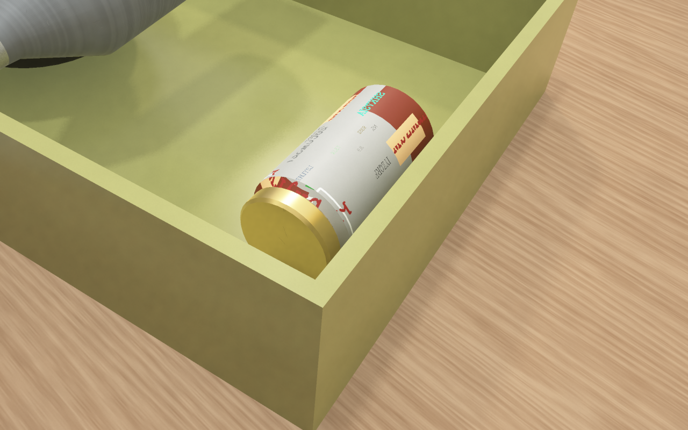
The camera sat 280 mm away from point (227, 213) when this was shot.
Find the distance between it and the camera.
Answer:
280 mm.
